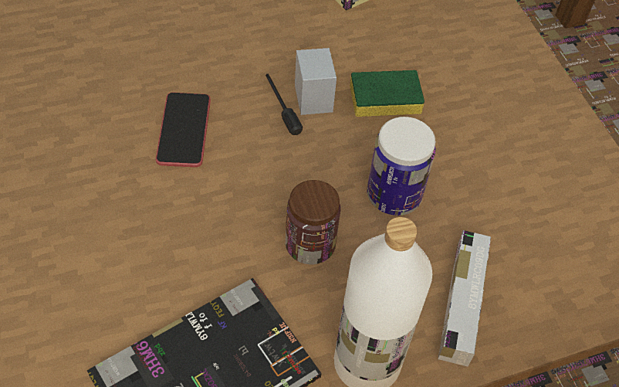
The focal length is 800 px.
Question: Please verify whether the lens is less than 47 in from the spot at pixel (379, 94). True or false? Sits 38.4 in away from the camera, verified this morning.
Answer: True.

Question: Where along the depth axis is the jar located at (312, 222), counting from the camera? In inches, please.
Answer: 31.1

